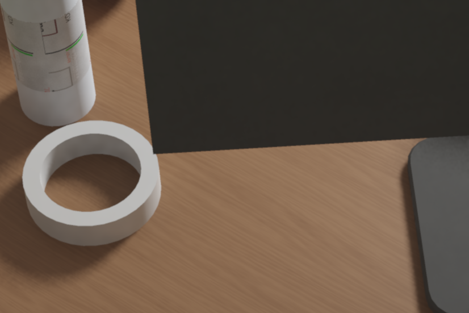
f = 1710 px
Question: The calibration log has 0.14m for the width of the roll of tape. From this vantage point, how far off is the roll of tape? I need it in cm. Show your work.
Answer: Physical span = 14.0 cm (from the question)
Opposite edges: (25, 192), (159, 173)
Apparent span = sqrt((159 - 25)**2 + (192 - 173)**2) = 135 px
Distance = focal length * physical span / apparent span = 1710 * 14.0 / 135 = 177.3 cm
